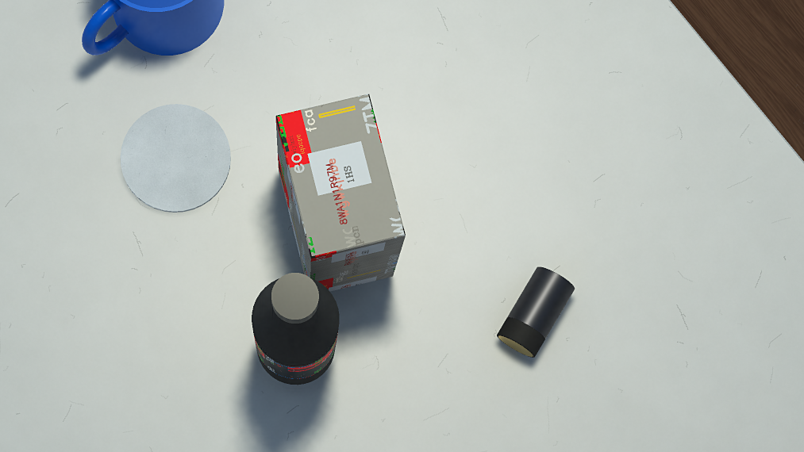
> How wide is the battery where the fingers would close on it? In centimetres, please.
3.2 centimetres
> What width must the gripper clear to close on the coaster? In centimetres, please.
8.5 centimetres
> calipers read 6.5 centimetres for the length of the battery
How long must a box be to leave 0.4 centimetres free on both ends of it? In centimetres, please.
7.3 centimetres
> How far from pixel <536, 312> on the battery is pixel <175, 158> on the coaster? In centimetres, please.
30.1 centimetres
